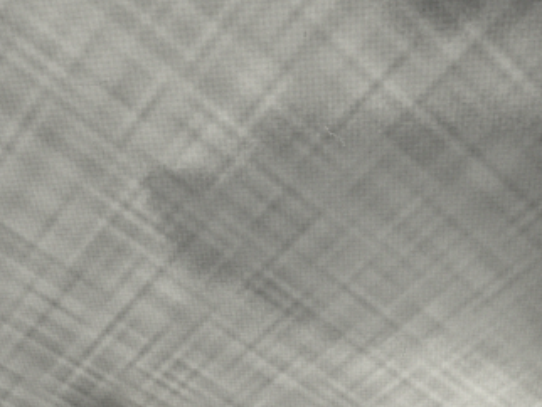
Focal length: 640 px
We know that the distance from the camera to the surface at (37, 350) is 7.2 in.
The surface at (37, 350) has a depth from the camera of 7.2 in.
